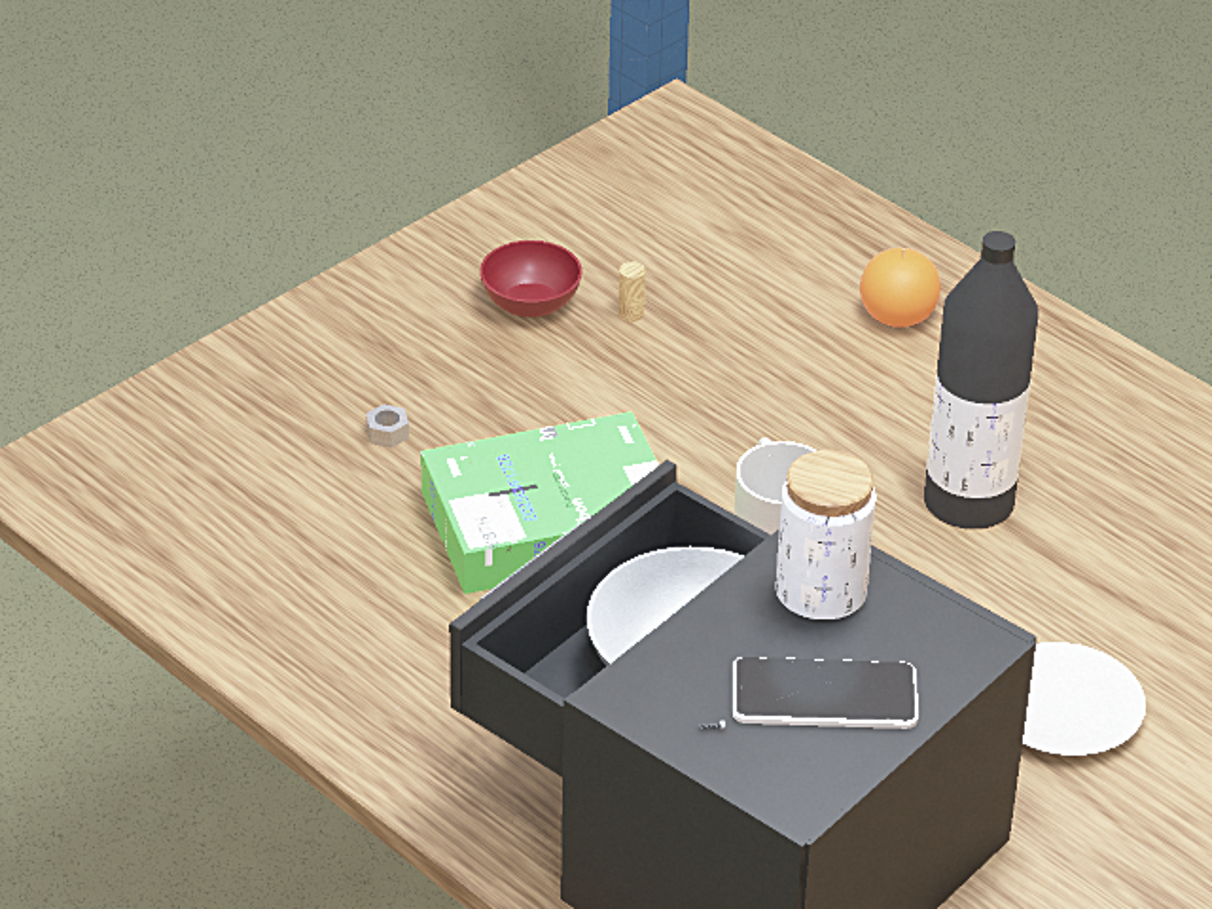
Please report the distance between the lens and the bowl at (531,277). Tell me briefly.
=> Depth: 3.55 meters.
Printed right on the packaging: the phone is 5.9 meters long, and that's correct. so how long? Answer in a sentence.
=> Roughly 0.15 meters. The 5.9 meters figure must have the wrong number or unit.
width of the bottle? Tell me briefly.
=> Just about 0.09 meters.
